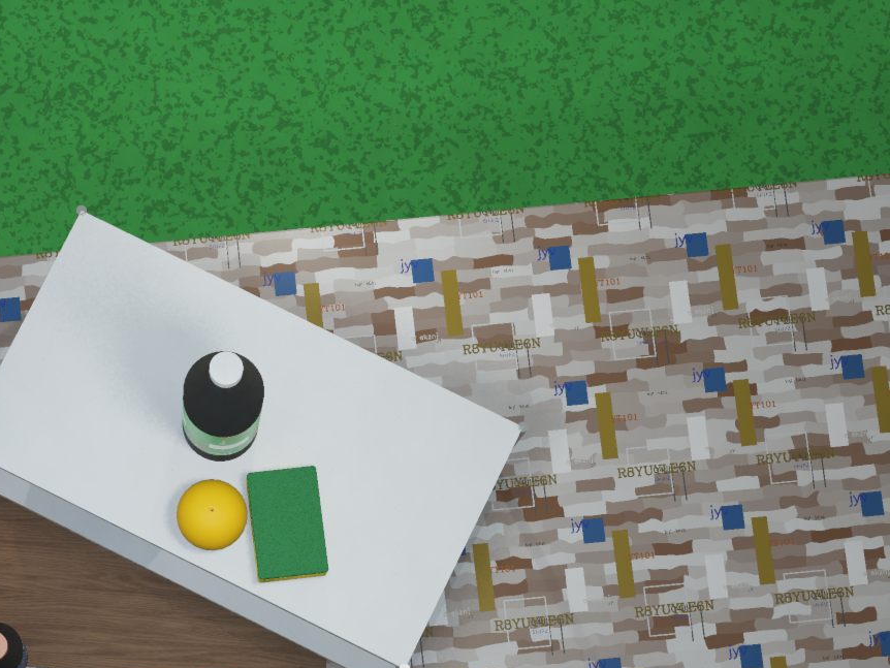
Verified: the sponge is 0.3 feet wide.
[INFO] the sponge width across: 0.3 feet
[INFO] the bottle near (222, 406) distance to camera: 11.2 feet
